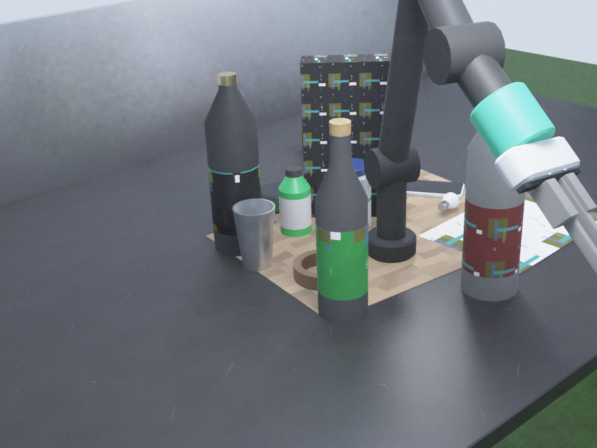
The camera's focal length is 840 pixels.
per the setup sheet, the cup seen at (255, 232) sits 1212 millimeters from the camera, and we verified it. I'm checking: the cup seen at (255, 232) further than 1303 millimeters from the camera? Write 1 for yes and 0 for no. 0
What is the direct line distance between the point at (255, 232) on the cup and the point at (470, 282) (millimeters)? 312 millimeters
